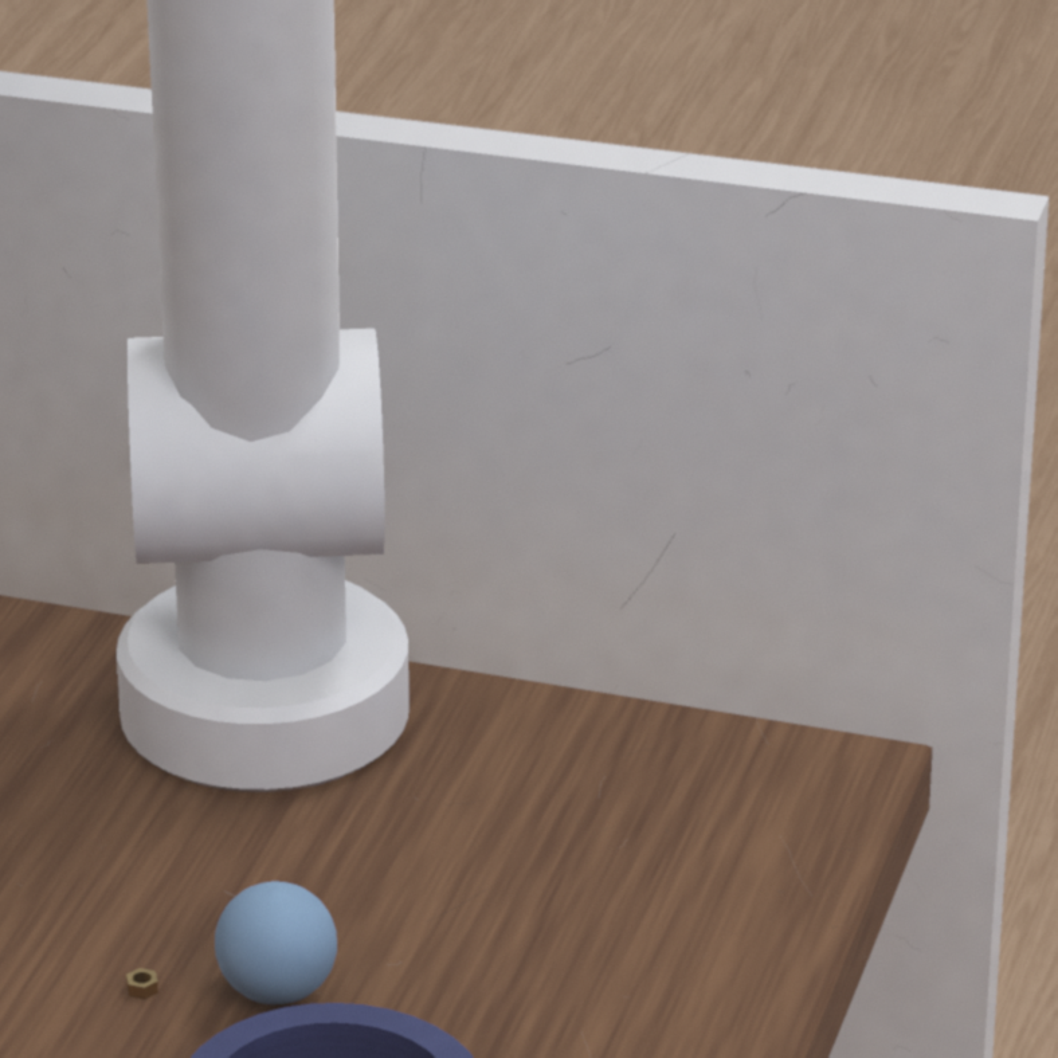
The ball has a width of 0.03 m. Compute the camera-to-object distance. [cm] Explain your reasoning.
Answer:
True size = 3.0 cm (given)
Opposite edges: (215, 943), (336, 943)
Apparent size = 336 - 215 = 121 px
Focal length ≈ 4460 px
Distance from the camera = focal length × true size / apparent size = 4460 × 3.0 / 121 = 110.6 cm
